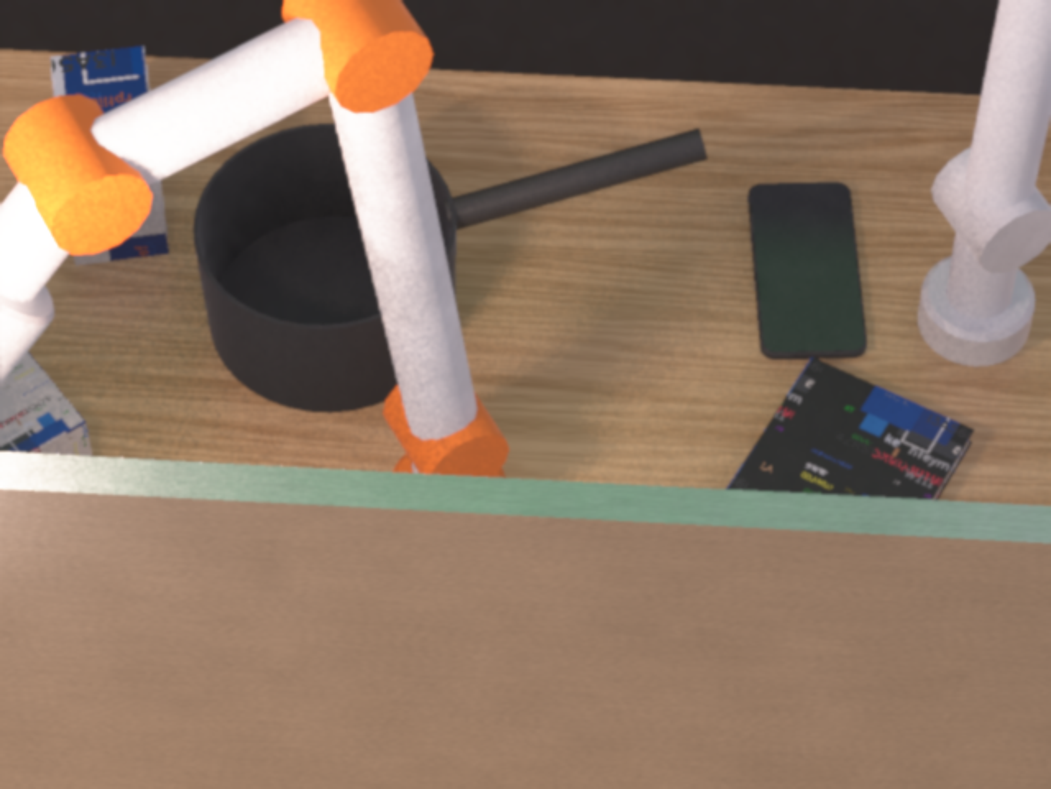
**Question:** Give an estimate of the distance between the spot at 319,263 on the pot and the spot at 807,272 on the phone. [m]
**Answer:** 0.33 m.

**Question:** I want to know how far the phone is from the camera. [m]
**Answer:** 2.17 m.

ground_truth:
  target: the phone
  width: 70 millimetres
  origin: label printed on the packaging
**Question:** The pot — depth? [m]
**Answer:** 2.18 m.

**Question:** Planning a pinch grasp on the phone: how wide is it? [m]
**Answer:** 0.07 m.

